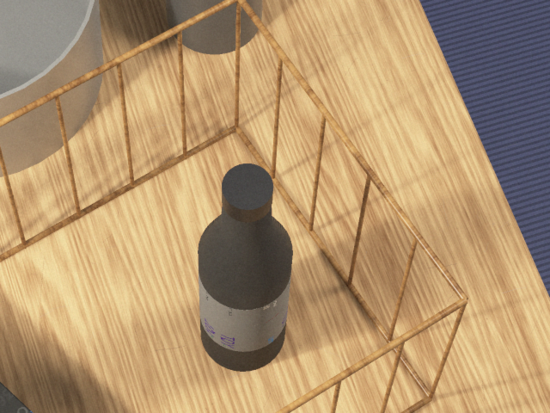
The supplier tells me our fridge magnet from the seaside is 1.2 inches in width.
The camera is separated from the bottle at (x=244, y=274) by 38.8 inches.
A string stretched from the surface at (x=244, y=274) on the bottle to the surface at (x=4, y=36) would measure 13.9 inches.
